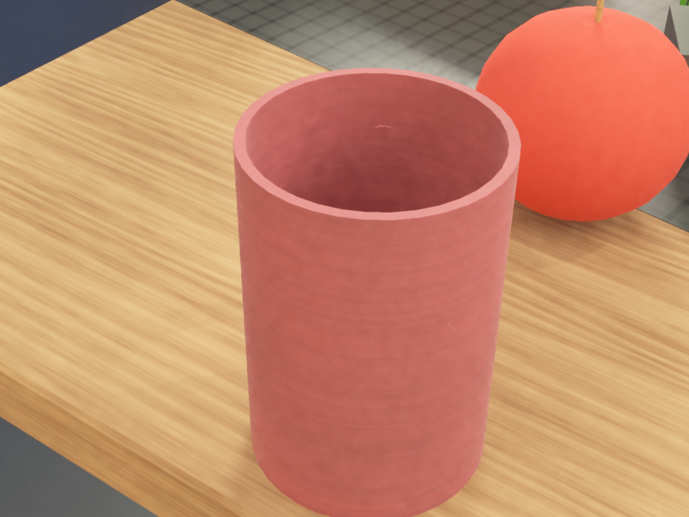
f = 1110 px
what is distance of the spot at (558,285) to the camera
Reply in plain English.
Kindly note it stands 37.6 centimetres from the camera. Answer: 37.6 centimetres, going by the figure you gave.
